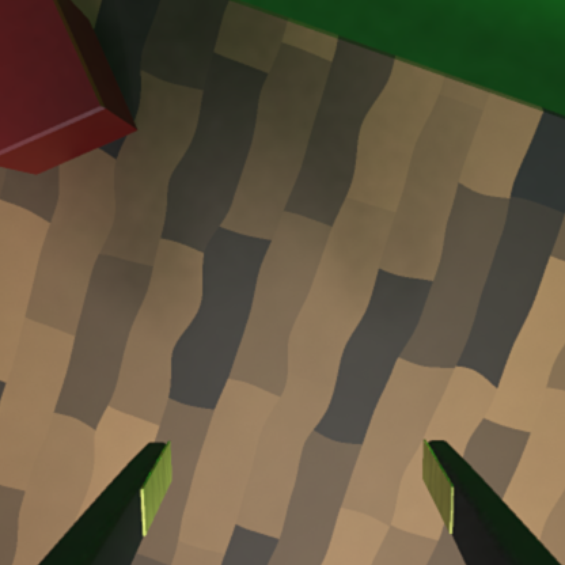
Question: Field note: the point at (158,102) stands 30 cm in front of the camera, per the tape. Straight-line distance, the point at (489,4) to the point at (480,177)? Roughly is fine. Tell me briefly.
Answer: As the crow flies, the point at (489,4) to the point at (480,177) is 53 cm.

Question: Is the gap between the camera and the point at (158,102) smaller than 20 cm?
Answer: no

